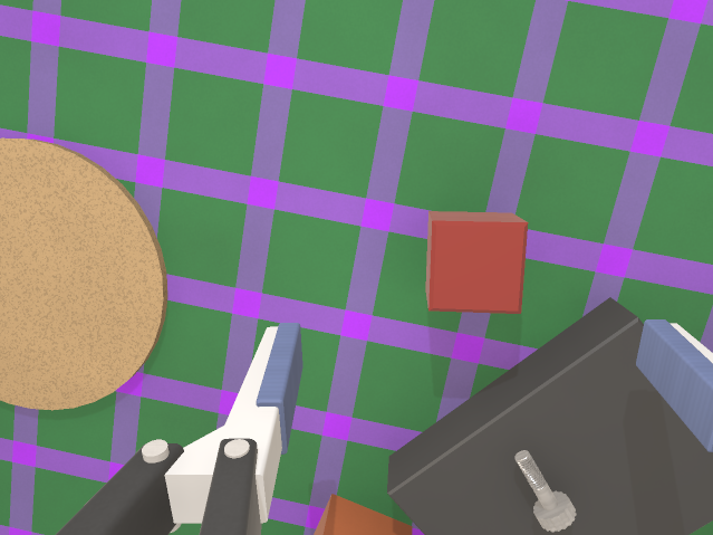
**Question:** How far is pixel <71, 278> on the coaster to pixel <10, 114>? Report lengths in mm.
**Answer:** 61 mm

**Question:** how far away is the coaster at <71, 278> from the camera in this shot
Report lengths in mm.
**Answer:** 201 mm

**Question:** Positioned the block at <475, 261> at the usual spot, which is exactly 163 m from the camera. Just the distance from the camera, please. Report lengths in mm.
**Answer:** About 163 mm, going by the photo. Is 163 m a typo?

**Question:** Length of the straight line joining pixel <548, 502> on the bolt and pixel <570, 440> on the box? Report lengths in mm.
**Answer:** 20 mm

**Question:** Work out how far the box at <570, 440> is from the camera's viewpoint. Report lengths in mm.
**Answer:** 175 mm

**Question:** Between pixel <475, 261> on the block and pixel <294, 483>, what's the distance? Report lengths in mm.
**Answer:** 117 mm

